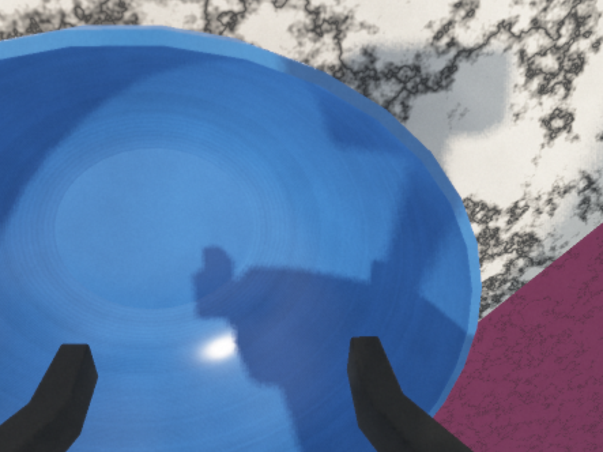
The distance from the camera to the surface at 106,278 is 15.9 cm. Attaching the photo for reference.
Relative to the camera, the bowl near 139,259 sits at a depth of 15.8 cm.
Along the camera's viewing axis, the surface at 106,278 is 15.9 cm out.
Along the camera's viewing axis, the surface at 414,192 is 11.5 cm out.
